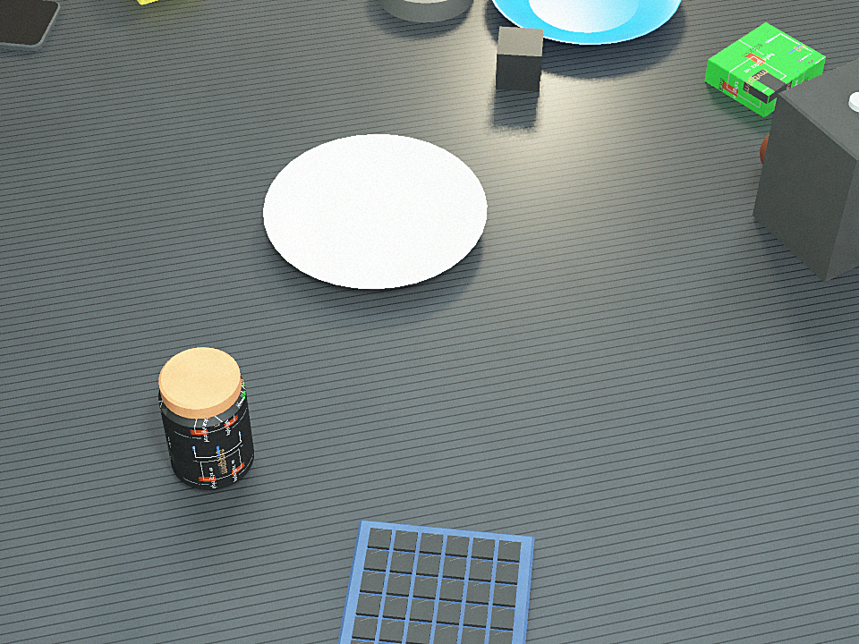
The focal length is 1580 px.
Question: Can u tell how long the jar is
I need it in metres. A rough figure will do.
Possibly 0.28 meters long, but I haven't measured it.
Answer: 0.11

